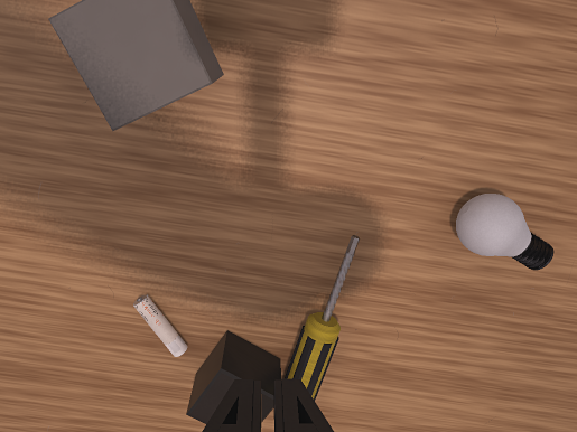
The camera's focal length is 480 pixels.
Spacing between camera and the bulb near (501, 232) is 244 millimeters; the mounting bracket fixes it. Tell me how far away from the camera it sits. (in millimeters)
244 millimeters
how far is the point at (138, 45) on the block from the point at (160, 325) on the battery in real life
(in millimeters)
approx. 164 millimeters
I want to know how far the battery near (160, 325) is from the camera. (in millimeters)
approx. 287 millimeters
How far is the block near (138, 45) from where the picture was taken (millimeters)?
approx. 195 millimeters
